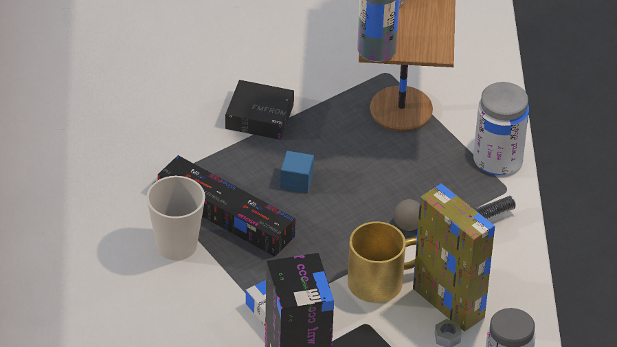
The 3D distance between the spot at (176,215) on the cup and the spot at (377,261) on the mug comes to 0.3m.
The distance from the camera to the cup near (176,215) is 3.5m.
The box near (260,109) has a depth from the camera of 3.7m.
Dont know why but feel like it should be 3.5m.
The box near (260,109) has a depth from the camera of 3.7m.
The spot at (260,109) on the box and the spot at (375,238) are 0.3m apart.
